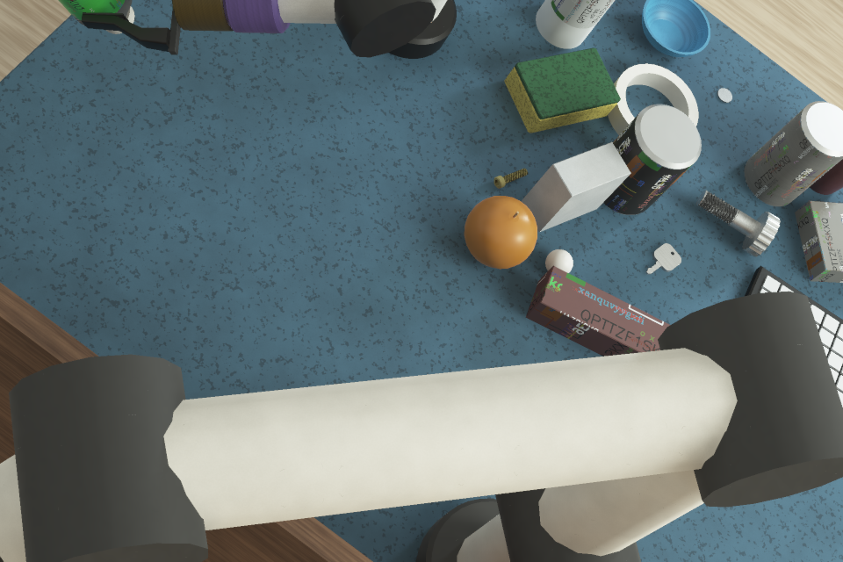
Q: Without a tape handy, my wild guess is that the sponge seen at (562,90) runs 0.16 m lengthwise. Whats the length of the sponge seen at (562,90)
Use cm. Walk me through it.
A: Distance ≈ 156.2 cm
Opposite edges: (513, 100), (610, 78)
Size in pixels = √((610 - 513)² + (100 - 78)²) = 99 px
Focal length ≈ 1480 px
True size = distance · size in pixels / focal length = 156.2 · 99 / 1480 = 10.4 cm
